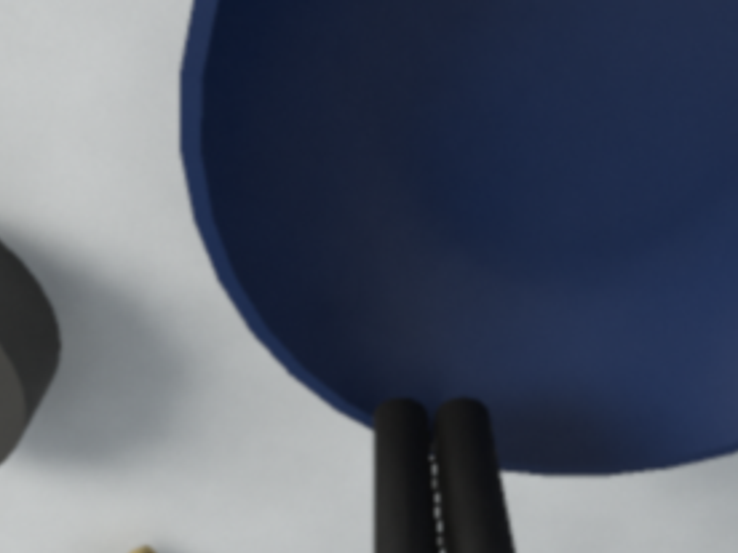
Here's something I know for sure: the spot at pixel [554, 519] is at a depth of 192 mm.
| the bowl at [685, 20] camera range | 110 mm |
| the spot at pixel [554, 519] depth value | 192 mm |
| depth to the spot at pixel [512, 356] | 142 mm |
